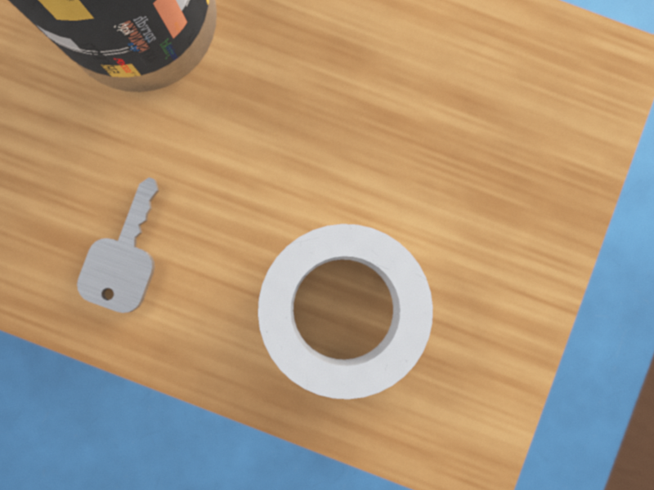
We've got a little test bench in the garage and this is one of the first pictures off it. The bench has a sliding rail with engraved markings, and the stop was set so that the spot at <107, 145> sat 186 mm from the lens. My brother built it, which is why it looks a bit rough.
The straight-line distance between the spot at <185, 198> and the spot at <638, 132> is 130 mm.
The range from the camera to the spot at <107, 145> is 186 mm.
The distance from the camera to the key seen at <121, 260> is 181 mm.
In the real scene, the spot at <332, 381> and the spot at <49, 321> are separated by 82 mm, point to point.
